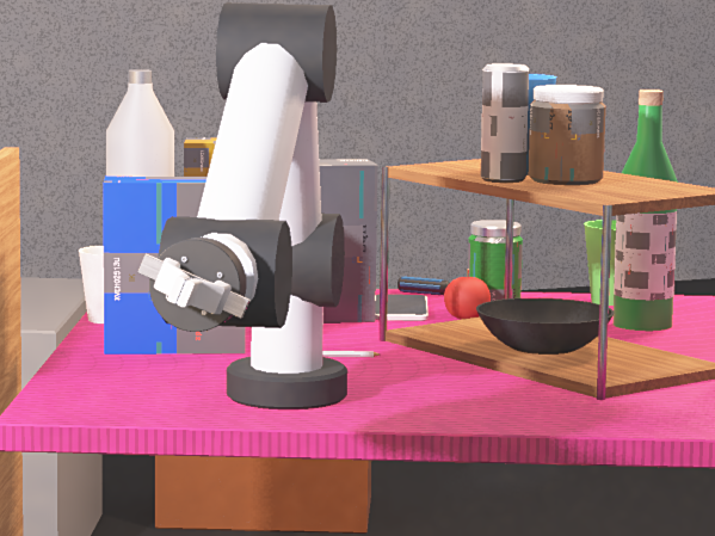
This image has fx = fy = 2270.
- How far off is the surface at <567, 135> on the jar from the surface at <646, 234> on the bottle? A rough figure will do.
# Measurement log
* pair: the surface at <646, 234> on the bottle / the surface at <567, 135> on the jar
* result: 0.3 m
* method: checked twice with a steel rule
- 0.3 m
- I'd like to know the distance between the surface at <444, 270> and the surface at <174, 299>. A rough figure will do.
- 4.6 m
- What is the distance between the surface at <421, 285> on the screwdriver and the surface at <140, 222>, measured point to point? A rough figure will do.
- 0.5 m
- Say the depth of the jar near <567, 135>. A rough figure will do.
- 2.5 m
